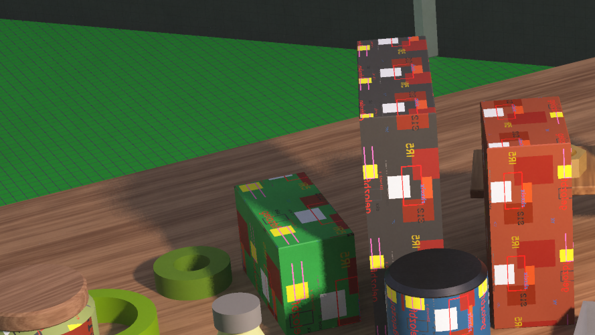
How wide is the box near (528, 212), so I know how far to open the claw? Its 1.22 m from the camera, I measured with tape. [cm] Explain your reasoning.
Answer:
Distance from the camera = 122.0 cm (your figure)
Endpoints: (484, 214), (571, 210)
Span in pixels = √((571 - 484)² + (214 - 210)²) = 87 px
Focal length ≈ 1860 px
Physical span = distance from the camera · span in pixels / focal length = 122.0 · 87 / 1860 = 5.7 cm
